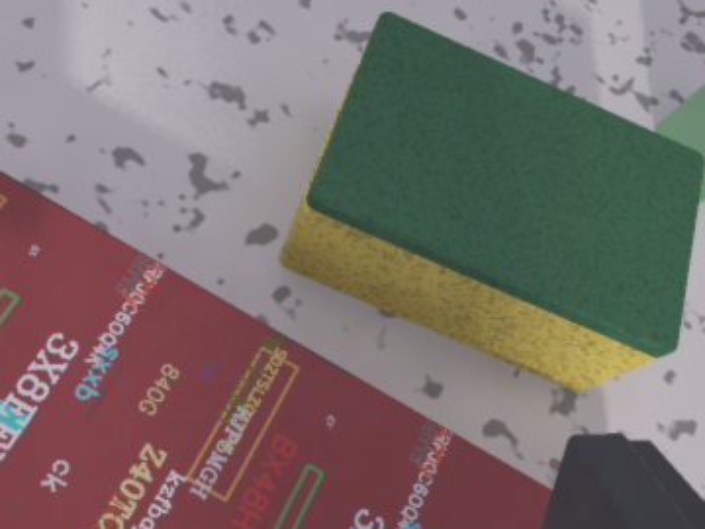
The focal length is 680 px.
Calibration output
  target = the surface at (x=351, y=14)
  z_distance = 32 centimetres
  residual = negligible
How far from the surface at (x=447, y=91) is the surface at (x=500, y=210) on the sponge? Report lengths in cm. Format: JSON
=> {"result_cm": 4.6}
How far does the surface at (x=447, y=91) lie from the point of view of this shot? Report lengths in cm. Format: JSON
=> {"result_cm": 24.6}
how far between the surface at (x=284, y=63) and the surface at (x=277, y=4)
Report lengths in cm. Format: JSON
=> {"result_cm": 3}
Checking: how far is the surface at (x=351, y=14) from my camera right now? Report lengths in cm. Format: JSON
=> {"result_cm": 32}
